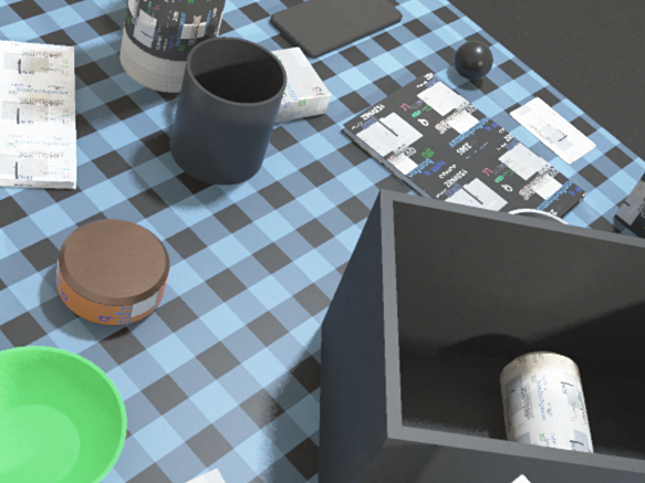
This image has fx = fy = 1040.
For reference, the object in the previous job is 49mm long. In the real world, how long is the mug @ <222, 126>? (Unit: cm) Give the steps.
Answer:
Distance ≈ 92.5 cm
Opposite edges: (212, 184), (243, 39)
Apparent size = √((243 − 212)² + (184 − 39)²) = 148 px
Physical size = distance × apparent size ÷ focal length = 92.5 × 148 ÷ 1040 = 13.2 cm
